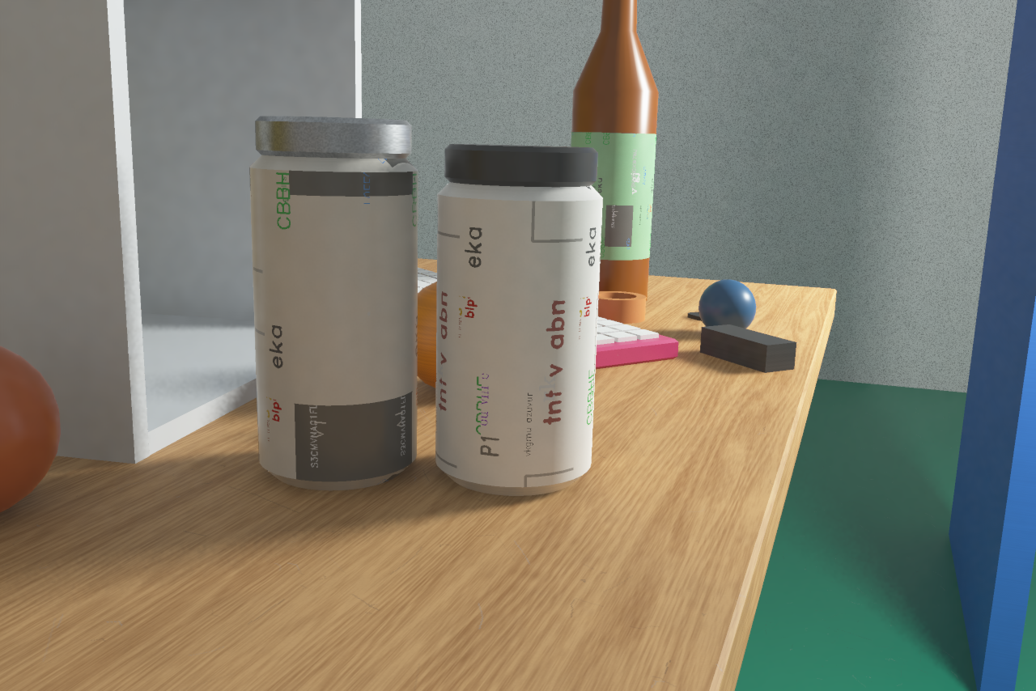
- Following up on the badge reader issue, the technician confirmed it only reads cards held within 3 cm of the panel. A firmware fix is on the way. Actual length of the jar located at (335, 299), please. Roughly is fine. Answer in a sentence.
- It's about 15 cm long.
